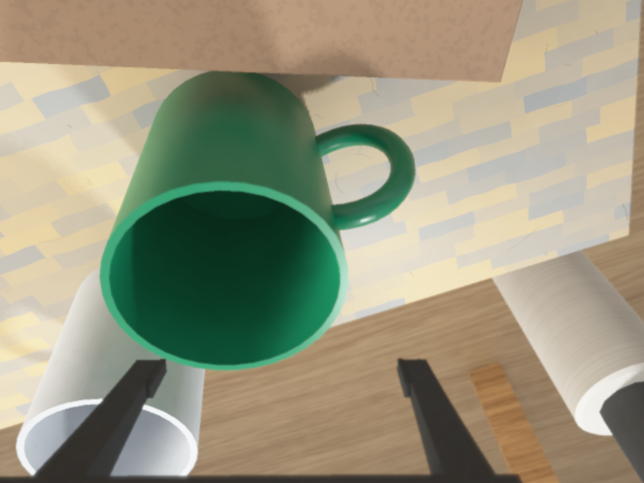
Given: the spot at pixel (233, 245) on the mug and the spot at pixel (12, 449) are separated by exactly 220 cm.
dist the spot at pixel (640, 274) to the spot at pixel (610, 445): 111.8 cm
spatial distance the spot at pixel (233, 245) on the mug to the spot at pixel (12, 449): 220 cm
